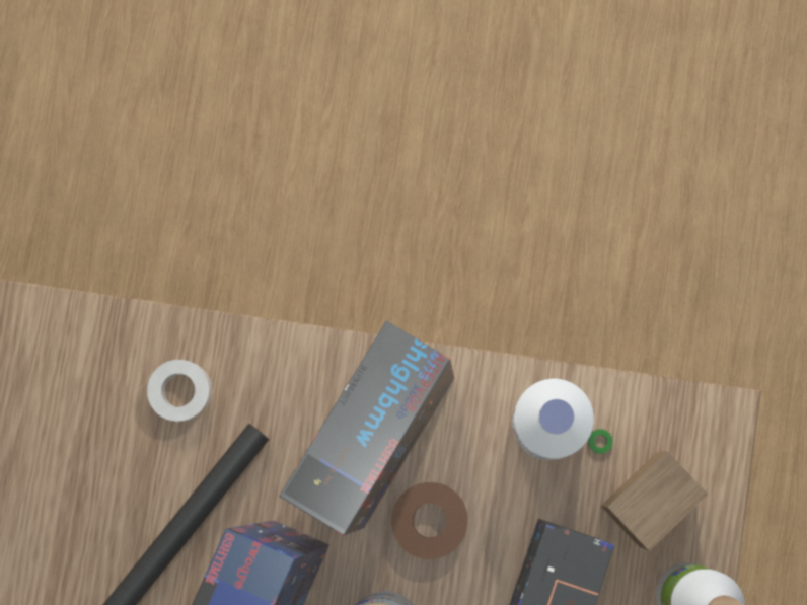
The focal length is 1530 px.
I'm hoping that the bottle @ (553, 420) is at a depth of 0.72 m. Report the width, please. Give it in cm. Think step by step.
Distance from the camera ≈ 134.0 cm
Edges: (512, 419), (592, 419)
Apparent span = 592 - 512 = 80 px
Actual span = distance from the camera · apparent span / focal length = 134.0 · 80 / 1530 = 7.0 cm
